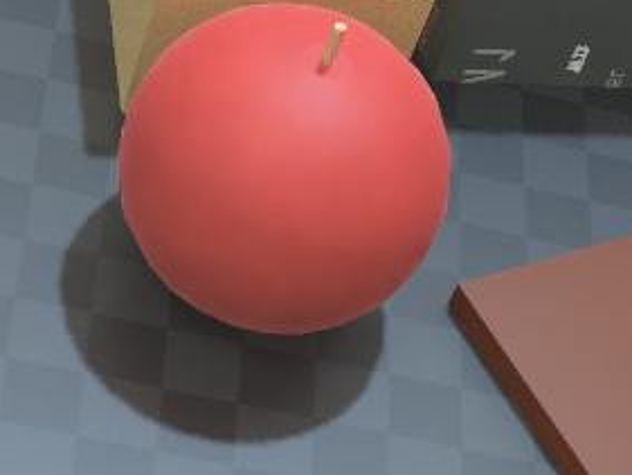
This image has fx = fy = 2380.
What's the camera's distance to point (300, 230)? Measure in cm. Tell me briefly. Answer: The distance from the camera to point (300, 230) is 48.9 cm.
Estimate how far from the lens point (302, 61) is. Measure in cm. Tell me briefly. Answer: The distance from the camera to point (302, 61) is 49.6 cm.
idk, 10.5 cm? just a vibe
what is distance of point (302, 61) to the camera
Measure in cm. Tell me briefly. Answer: The range from the camera to point (302, 61) is 49.6 cm.
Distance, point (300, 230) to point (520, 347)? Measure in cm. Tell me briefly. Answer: Point (300, 230) and point (520, 347) are 7.8 cm apart.
